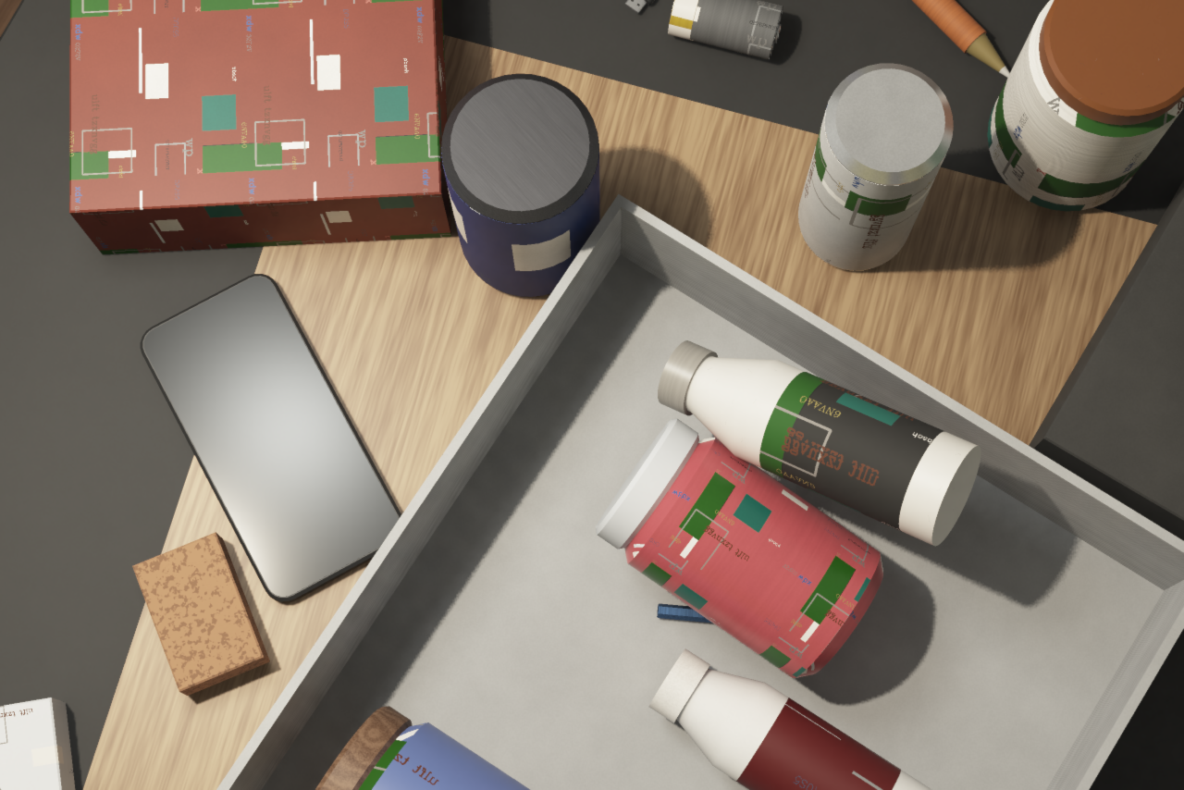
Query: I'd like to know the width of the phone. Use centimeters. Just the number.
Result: 7
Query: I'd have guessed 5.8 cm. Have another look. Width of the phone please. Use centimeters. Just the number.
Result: 7
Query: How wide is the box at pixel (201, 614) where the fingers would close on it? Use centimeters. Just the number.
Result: 4.1
